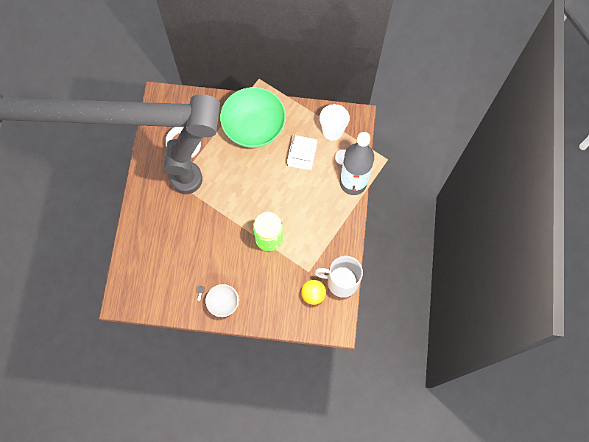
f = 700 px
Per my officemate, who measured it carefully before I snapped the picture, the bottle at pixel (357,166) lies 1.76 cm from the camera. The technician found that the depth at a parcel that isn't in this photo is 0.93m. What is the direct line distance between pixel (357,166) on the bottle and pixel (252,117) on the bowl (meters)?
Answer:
About 0.41m.
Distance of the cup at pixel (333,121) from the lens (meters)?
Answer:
About 2m.
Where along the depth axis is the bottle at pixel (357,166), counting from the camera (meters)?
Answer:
I think there's been a mix-up: it looks like 1.76m, not 1.76 cm.
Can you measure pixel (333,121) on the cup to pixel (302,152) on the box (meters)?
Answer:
About 0.14m.
